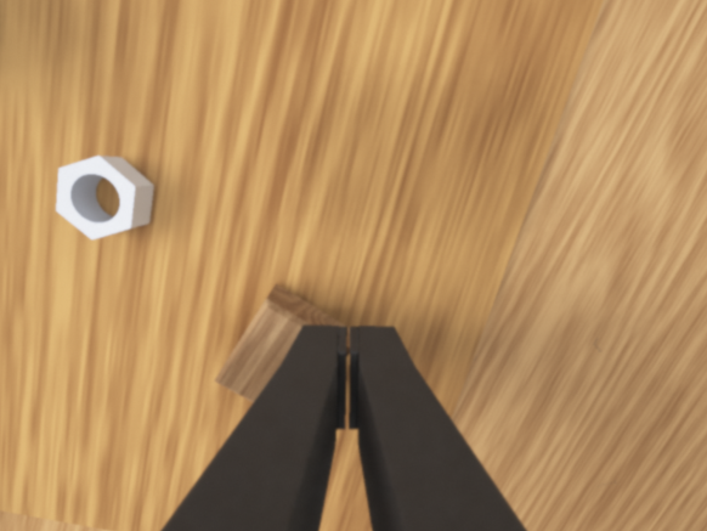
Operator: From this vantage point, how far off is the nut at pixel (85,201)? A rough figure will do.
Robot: Approx. 10 cm.
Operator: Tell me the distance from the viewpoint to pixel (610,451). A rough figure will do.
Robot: Approx. 13 cm.
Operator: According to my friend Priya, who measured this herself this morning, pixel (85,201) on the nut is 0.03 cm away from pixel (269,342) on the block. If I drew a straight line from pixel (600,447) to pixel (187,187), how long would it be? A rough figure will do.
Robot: Approx. 16 cm.
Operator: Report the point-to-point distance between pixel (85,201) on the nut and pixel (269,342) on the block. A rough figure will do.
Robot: I think there's been a mix-up: it looks like 6 cm, not 0.03 cm.
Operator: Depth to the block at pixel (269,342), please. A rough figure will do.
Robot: Approx. 10 cm.
